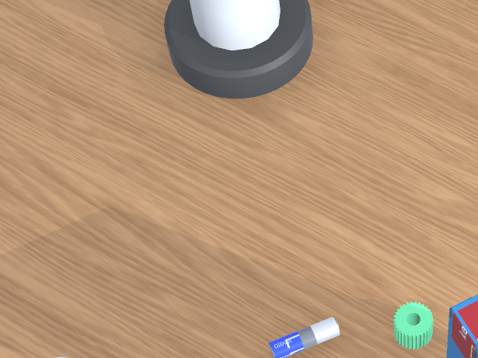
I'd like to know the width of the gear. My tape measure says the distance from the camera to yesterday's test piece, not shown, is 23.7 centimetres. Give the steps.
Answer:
Distance from the camera ≈ 96.8 cm
Endpoints: (394, 325), (432, 325)
Apparent size = 432 − 394 = 38 px
Focal length ≈ 1370 px
Real size = distance from the camera × apparent size ÷ focal length = 96.8 × 38 ÷ 1370 = 2.7 cm
